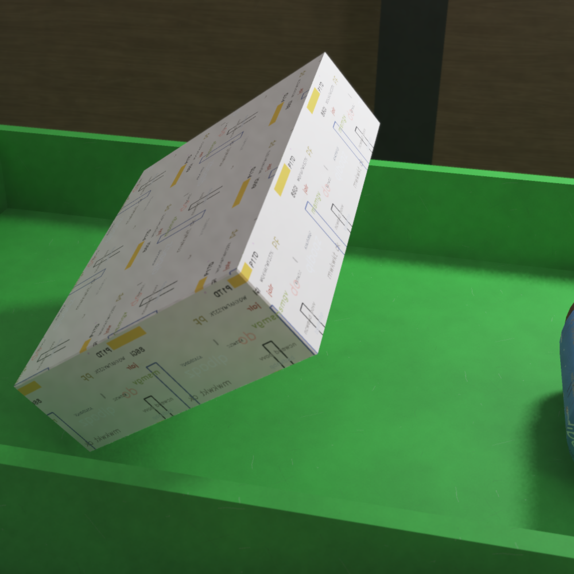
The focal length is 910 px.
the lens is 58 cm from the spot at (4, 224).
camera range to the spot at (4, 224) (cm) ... 58
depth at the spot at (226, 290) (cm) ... 30
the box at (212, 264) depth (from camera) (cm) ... 31
